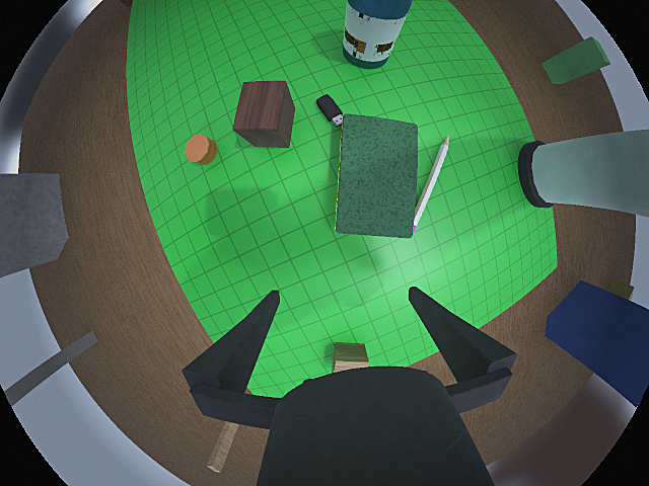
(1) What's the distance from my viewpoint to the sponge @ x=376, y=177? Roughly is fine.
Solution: 0.17 m from the camera.
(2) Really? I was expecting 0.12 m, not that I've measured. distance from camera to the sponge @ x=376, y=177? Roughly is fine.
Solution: 0.17 m, roughly.
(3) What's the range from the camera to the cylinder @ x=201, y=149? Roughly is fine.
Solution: 0.18 m from the camera.
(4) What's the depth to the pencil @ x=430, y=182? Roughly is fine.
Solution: Estimated at 0.19 m.
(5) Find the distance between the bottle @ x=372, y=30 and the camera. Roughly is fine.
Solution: Maybe 0.12 m.
